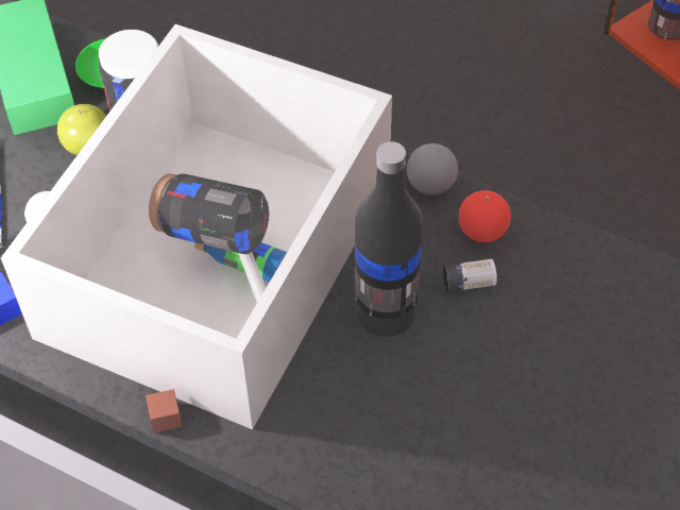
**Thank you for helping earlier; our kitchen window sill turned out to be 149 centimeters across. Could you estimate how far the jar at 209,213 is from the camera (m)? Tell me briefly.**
Around 1.52 m.

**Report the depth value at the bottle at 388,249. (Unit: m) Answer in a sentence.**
The camera is 1.42 m from the bottle at 388,249.

